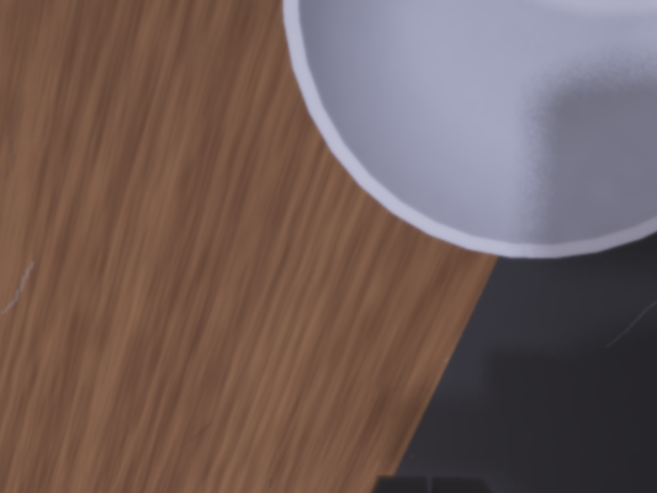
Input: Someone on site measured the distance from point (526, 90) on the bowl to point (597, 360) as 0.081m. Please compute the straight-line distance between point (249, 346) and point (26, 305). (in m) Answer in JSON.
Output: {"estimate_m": 0.068}
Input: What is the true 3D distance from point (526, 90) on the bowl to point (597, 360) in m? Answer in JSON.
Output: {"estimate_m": 0.081}
